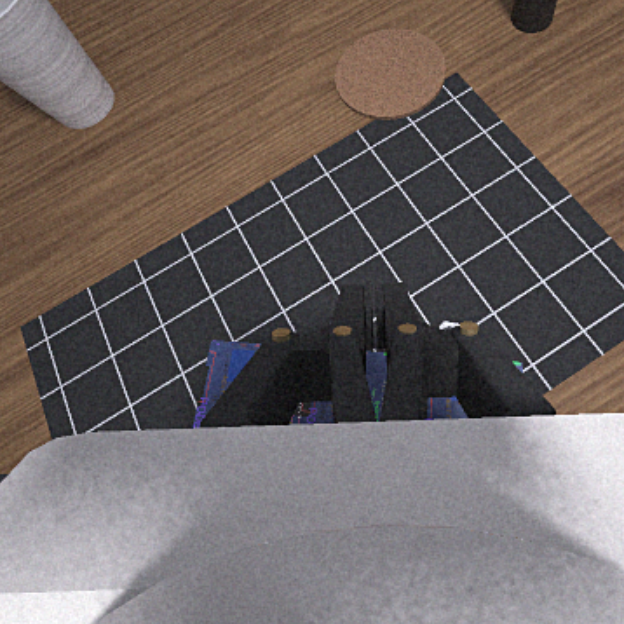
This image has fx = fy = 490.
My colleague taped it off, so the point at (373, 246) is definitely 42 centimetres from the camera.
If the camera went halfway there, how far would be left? 21 centimetres
